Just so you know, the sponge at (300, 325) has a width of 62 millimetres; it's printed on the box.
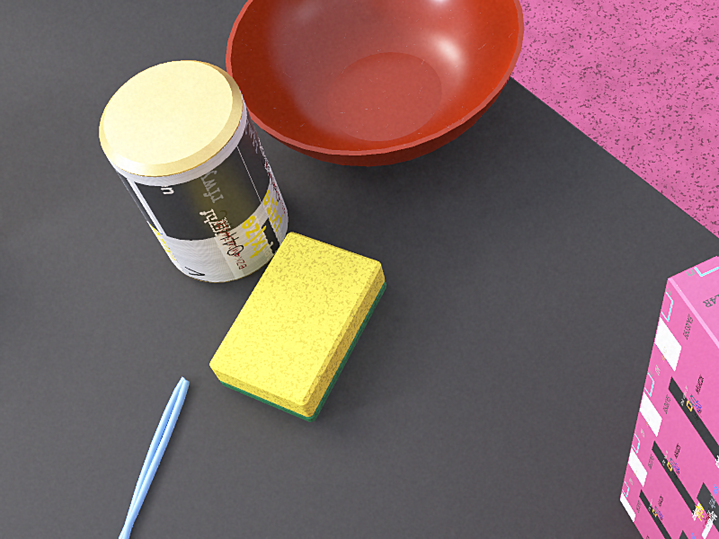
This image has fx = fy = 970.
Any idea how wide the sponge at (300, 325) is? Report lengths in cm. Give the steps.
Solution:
Physical size = 6.2 cm (as stated)
Answer: 6.2 cm
